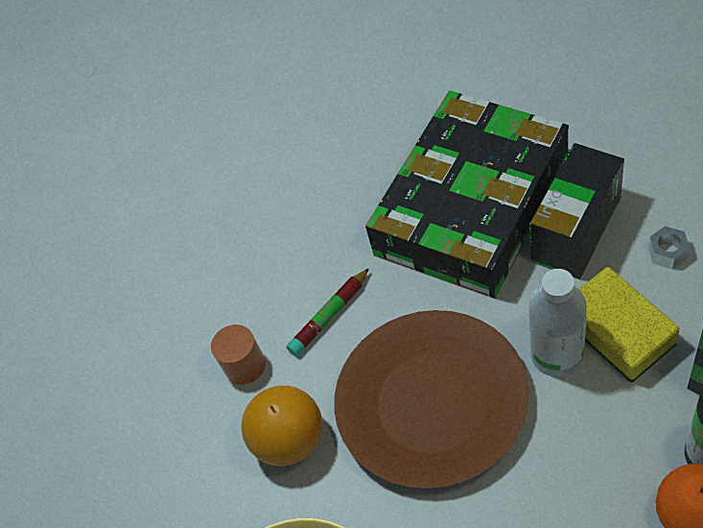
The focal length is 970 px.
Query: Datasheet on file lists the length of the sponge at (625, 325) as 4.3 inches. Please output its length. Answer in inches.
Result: 4.3
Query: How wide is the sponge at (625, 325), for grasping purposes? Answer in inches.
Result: 2.9
